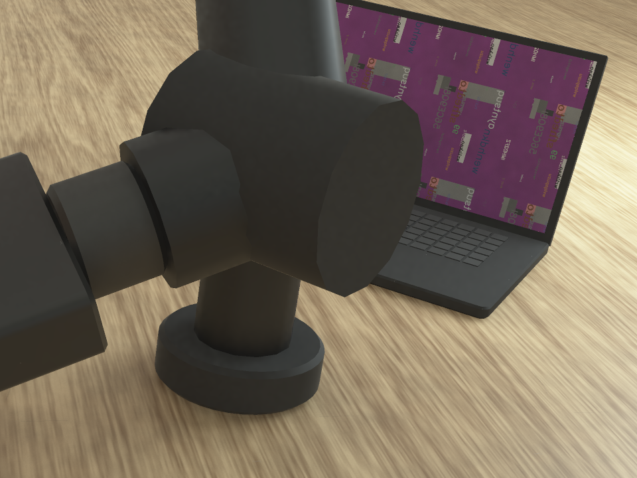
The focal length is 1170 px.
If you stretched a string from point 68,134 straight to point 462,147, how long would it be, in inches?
18.6 inches.
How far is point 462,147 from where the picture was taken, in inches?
51.1 inches.
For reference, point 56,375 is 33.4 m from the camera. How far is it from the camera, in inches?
I think there's been a mix-up: it looks like 33.4 inches, not 33.4 m.
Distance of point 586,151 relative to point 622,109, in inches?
14 inches.
